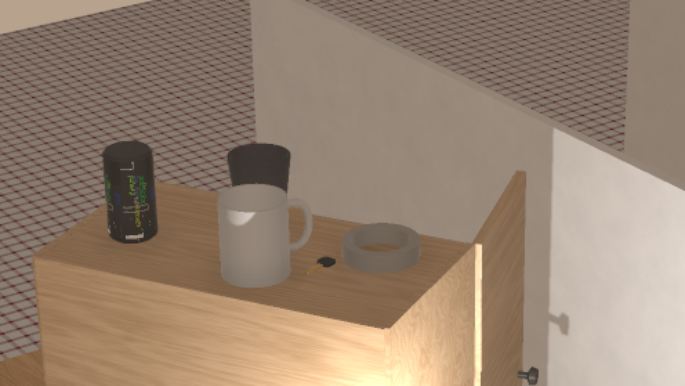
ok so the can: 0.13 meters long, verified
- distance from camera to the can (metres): 2.68
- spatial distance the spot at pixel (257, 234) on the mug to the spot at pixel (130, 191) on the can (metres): 0.21
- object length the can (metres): 0.13
